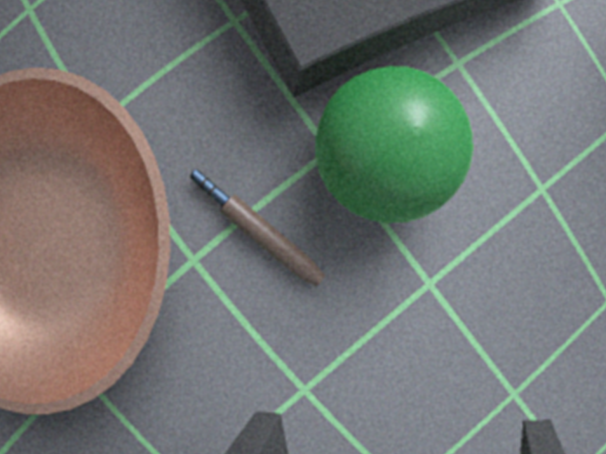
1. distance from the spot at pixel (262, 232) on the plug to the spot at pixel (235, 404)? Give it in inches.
2.2 inches
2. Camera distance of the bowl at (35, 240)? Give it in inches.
5.6 inches
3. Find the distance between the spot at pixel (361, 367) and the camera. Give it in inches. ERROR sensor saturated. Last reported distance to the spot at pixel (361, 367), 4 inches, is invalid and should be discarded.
6 inches
